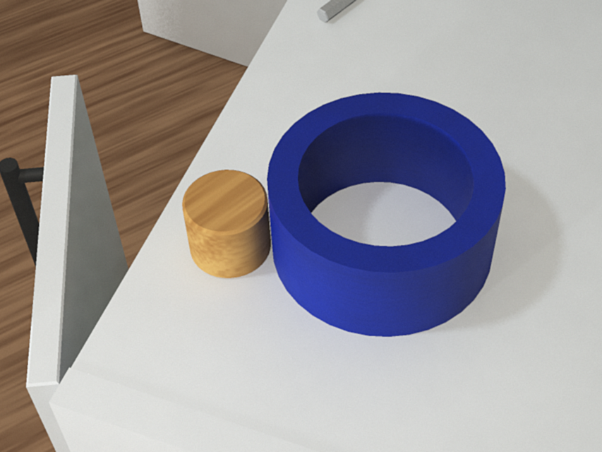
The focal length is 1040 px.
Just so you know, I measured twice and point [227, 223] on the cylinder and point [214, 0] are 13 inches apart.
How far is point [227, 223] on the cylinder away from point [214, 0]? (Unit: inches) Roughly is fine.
13 inches
